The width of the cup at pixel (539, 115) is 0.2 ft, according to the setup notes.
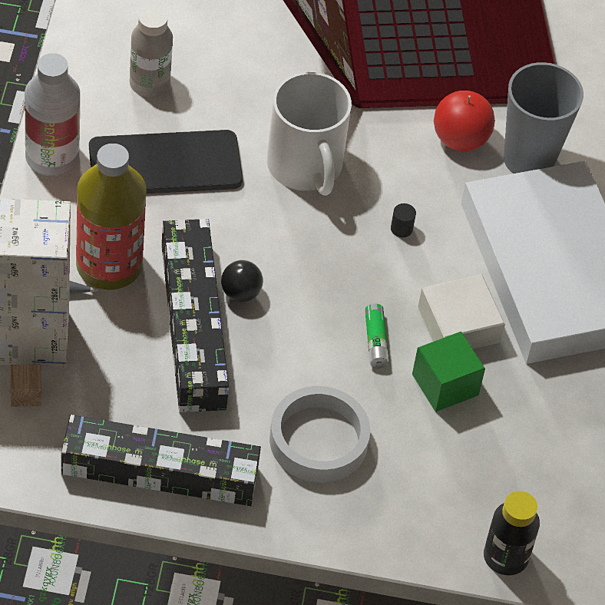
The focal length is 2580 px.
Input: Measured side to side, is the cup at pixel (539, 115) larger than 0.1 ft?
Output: yes
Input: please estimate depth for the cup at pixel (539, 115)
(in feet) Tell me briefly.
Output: The distance from the camera to the cup at pixel (539, 115) is 8 ft.
